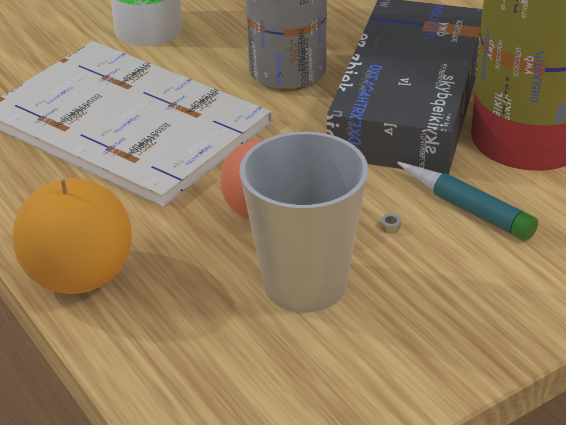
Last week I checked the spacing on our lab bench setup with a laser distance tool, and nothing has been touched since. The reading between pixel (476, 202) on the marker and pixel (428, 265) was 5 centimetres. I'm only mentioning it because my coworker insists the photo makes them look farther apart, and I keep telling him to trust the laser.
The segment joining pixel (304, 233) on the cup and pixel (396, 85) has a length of 18 centimetres.
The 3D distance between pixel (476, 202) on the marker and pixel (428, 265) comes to 5 centimetres.
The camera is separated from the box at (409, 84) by 70 centimetres.
